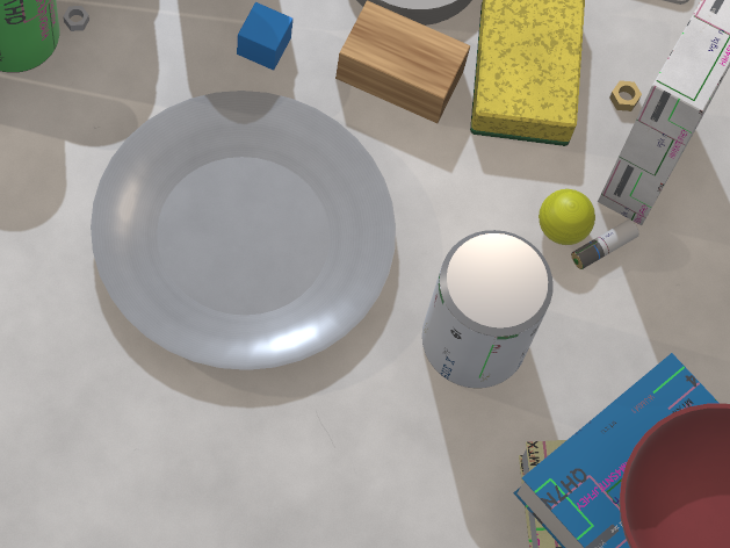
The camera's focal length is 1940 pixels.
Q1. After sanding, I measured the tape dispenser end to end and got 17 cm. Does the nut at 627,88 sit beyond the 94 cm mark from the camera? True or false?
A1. true

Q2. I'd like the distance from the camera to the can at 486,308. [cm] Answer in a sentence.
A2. The can at 486,308 is at a depth of 124 cm.

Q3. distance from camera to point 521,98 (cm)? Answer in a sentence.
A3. Point 521,98 has a depth from the camera of 139 cm.

